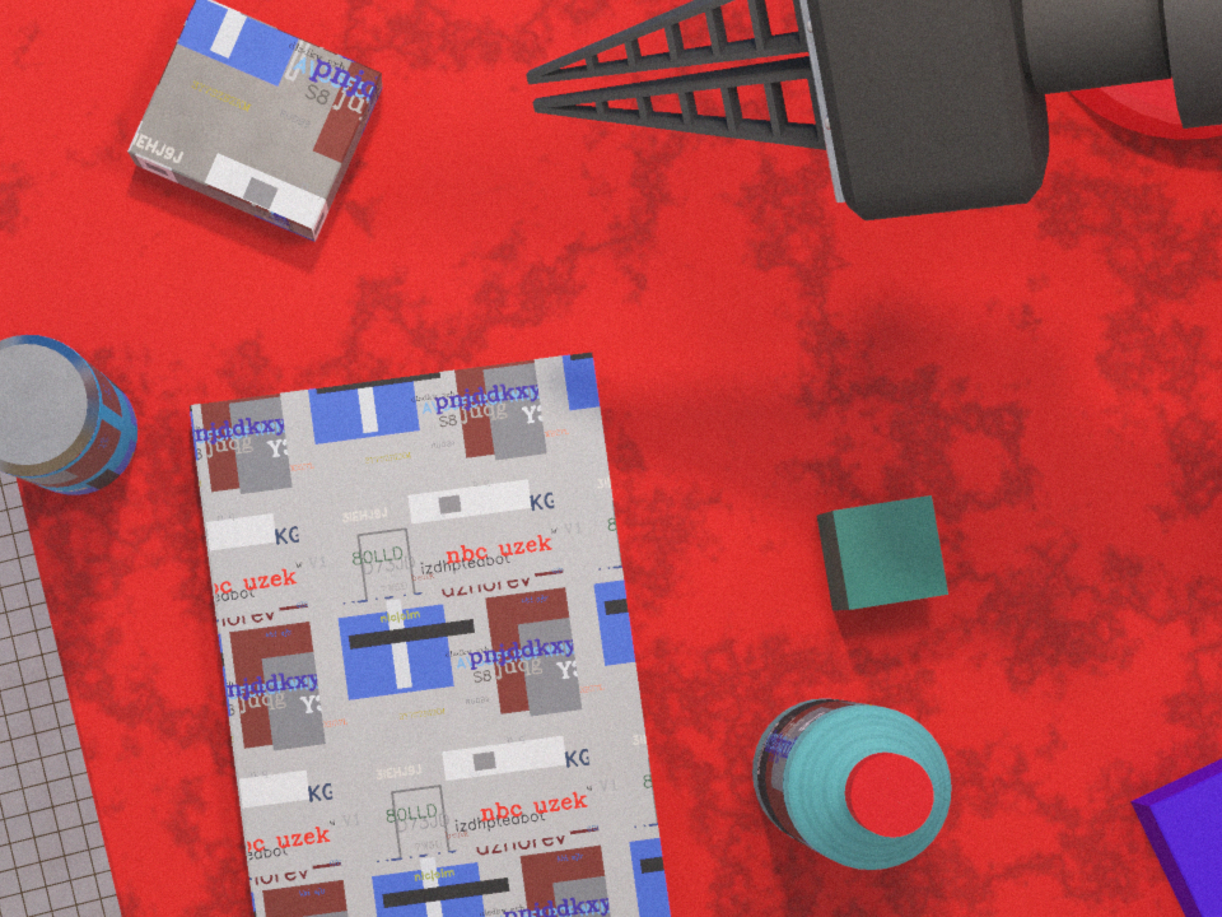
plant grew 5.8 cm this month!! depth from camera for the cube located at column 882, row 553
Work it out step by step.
Physical size ≈ 4.6 cm
Edge pixels: (825, 563), (938, 544)
Apparent size = √((938 - 825)² + (563 - 544)²) = 115 px
Focal length ≈ 2450 px
Distance = focal length · physical size / apparent size = 2450 · 4.6 / 115 = 98.0 cm
